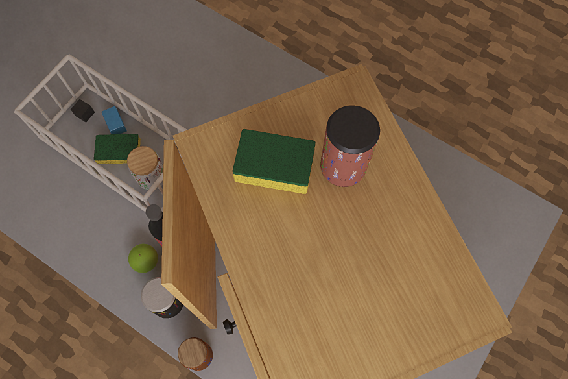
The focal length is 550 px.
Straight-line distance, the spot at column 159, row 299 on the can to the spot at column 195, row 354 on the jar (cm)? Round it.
14
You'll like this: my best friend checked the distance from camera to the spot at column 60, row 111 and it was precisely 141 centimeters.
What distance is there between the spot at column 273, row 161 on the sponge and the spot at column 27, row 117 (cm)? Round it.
78
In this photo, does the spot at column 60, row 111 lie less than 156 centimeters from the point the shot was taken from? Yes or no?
Yes
